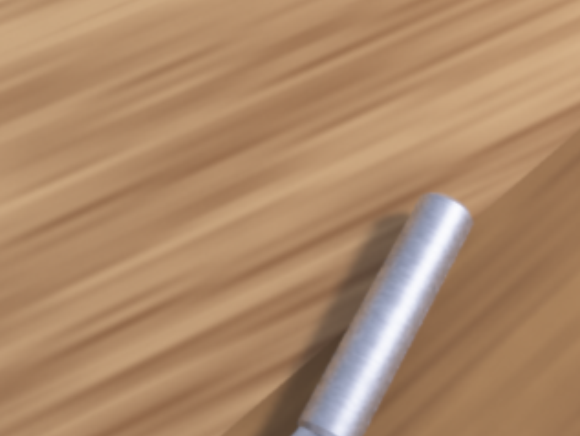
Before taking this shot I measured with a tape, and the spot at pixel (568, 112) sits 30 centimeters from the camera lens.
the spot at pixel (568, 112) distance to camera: 30 centimeters
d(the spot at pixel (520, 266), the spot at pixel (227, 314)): 6 centimeters
